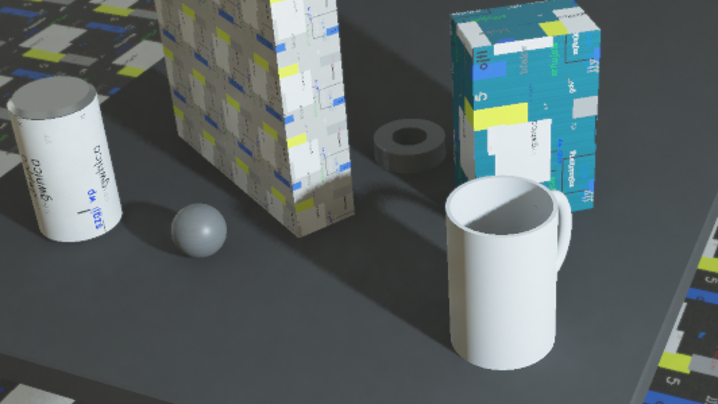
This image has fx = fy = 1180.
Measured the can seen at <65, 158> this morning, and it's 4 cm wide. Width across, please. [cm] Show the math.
True size = 4.0 cm (given)
Answer: 4.0 cm
